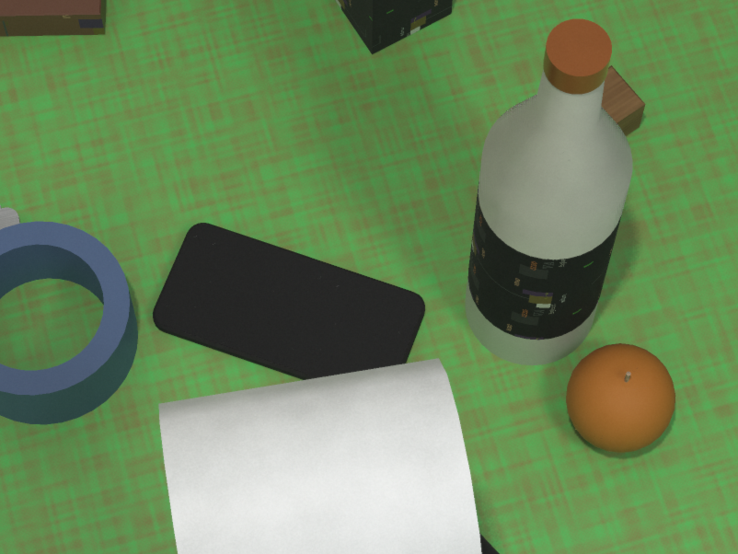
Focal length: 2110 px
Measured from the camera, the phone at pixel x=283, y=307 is 121.9 cm away.
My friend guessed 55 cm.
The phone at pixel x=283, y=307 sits 121.9 cm from the camera.
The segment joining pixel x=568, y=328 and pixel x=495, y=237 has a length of 11.1 cm.
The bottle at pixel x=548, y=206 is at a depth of 103.4 cm.
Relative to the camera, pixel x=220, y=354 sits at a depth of 121.6 cm.
